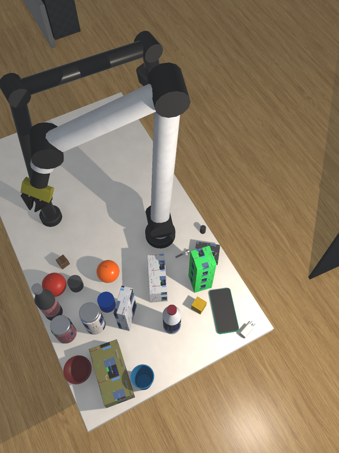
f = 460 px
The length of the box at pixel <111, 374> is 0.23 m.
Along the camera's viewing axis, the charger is 1.89 m out.
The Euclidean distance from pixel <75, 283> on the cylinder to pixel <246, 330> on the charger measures 0.75 m.
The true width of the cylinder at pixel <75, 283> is 0.06 m.
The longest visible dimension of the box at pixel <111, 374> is 0.23 m.
